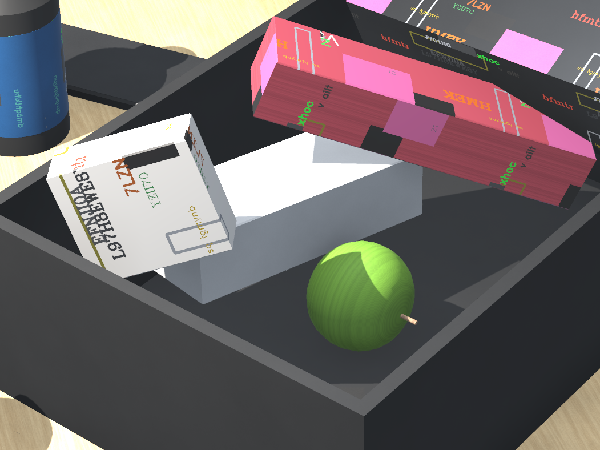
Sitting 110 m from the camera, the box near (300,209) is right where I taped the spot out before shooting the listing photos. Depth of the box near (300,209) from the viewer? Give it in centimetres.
Roughly 113 cm. The 110 m figure must have the wrong number or unit.
